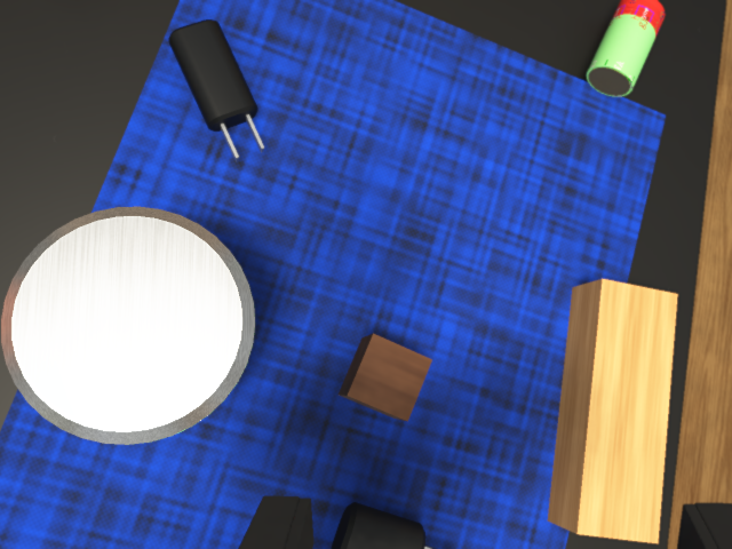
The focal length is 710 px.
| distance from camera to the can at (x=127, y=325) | 22 centimetres |
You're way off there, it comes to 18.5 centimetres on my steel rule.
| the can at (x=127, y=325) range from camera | 18.5 centimetres |
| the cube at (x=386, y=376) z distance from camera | 26.3 centimetres |
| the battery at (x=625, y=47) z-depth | 30.7 centimetres |
